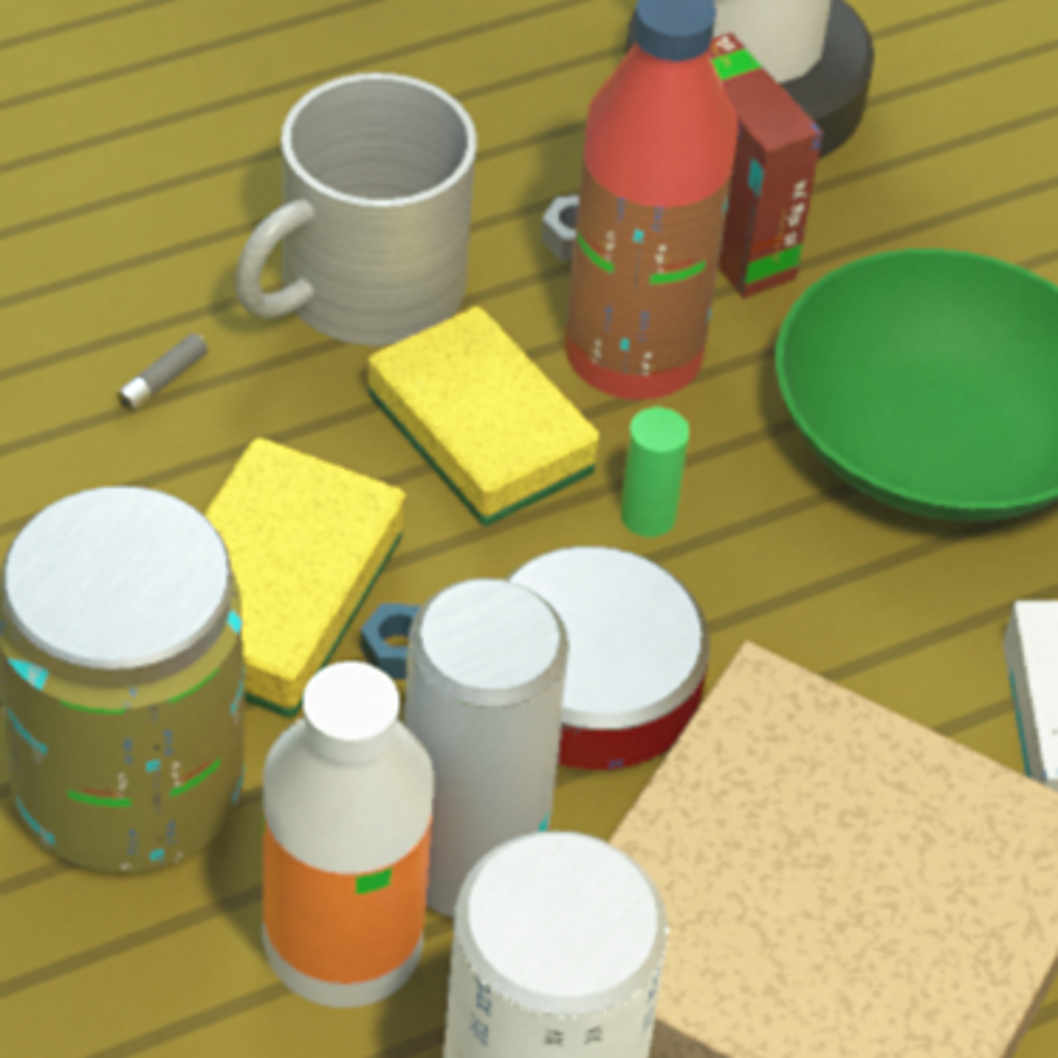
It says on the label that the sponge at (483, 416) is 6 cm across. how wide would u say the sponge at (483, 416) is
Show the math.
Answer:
Actual size = 6.0 cm (your figure)
Answer: 6.0 cm
